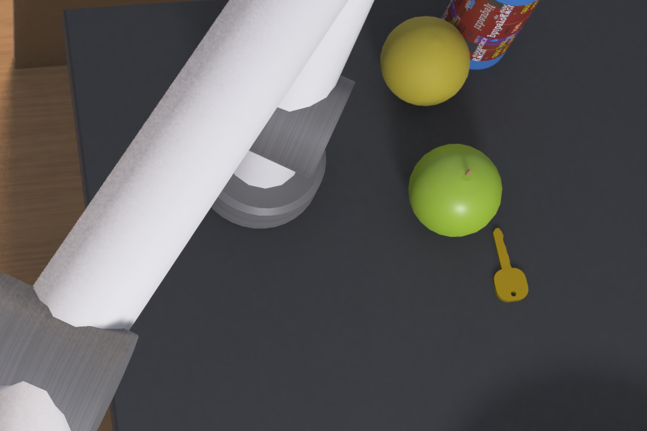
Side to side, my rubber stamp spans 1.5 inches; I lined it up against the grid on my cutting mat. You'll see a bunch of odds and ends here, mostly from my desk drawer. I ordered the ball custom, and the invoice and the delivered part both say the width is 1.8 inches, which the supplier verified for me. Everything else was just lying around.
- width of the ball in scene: 1.8 inches
